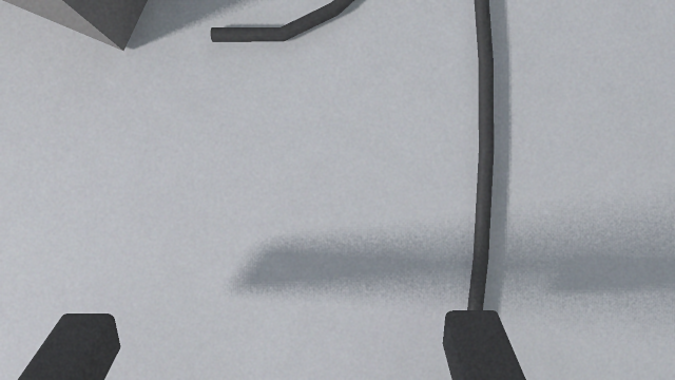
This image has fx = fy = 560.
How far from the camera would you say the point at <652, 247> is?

Approx. 11.9 cm

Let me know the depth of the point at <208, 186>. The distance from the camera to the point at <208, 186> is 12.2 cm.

12.2 cm

